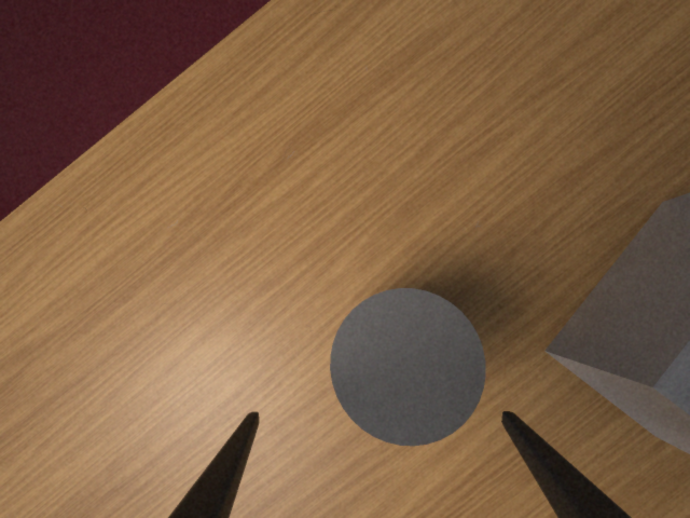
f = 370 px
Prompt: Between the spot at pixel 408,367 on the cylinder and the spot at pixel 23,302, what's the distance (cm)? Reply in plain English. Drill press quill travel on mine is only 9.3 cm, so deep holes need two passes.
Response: Looks like 18.6 cm.

